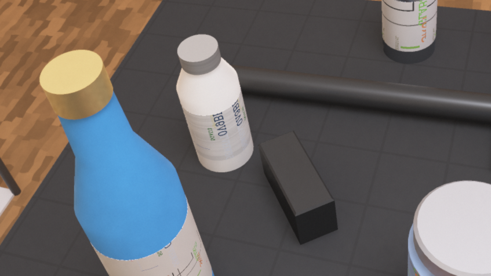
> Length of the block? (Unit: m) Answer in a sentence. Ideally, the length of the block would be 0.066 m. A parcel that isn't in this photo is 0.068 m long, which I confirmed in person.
I make the block about 0.082 m.
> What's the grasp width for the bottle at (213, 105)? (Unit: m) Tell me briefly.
Close to 0.046 m.
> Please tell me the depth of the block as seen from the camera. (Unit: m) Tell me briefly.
Roughly 0.497 m.
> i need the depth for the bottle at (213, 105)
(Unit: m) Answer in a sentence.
The camera is 0.514 m from the bottle at (213, 105).
